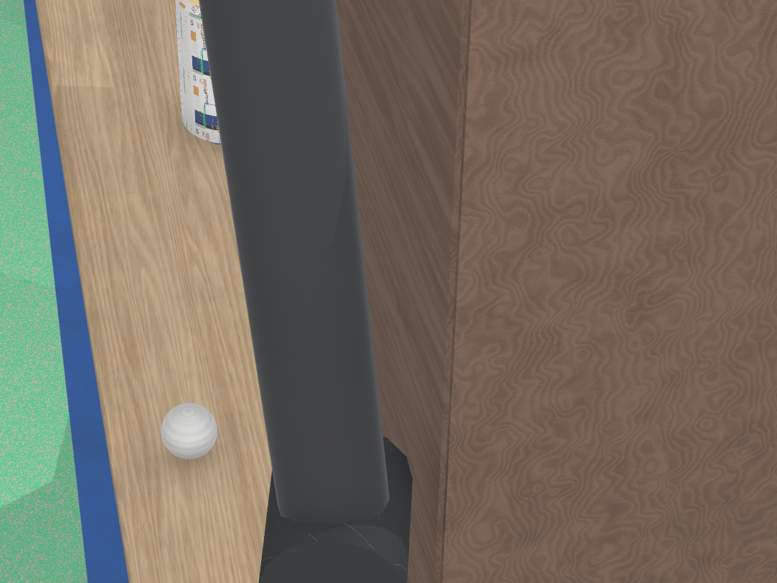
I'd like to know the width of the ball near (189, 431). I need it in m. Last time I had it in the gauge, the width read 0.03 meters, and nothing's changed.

0.03 meters wide.

